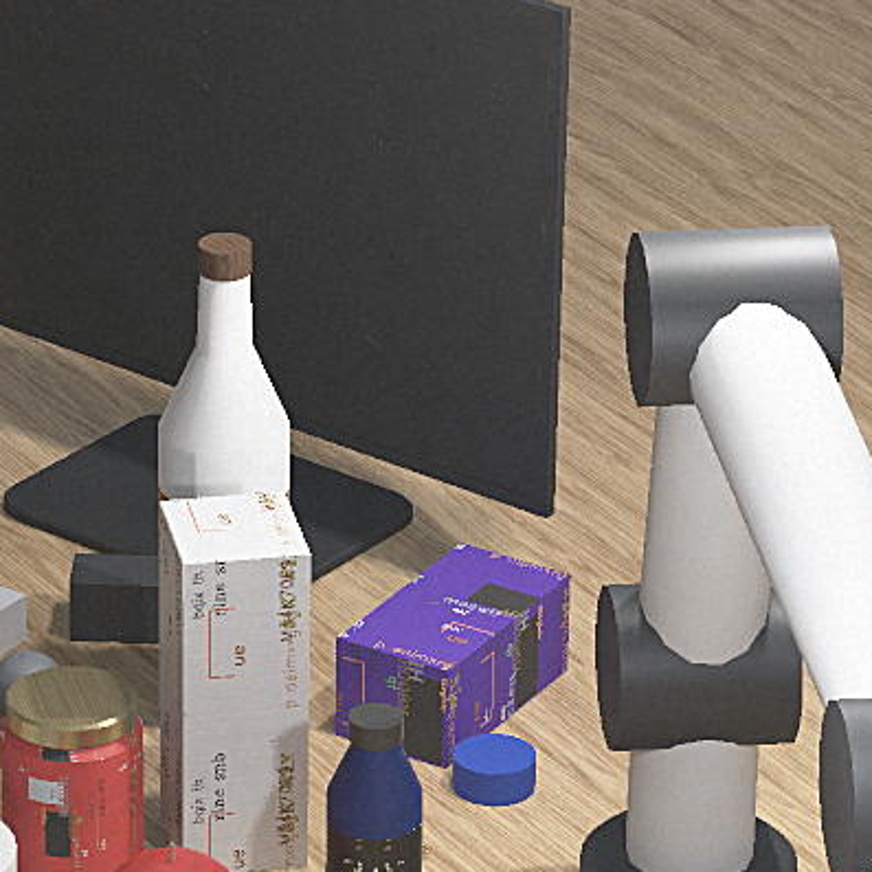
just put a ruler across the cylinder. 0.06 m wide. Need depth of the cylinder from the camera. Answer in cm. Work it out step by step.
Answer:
Actual span = 6.0 cm, as given
Opposite edges: (453, 769), (534, 769)
Apparent span = 534 − 453 = 81 px
Focal length ≈ 5890 px
Distance = focal length × actual span / apparent span = 5890 × 6.0 / 81 = 436.3 cm
